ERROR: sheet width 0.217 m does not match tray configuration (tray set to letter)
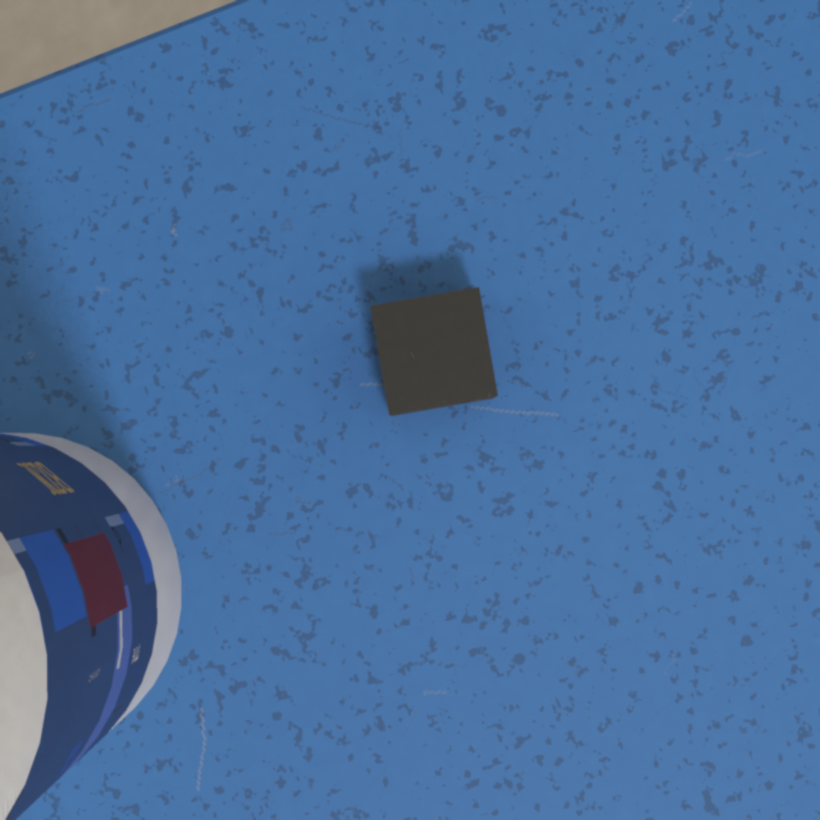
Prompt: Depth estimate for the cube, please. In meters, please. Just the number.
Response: 0.403

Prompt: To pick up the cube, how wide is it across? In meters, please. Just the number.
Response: 0.028

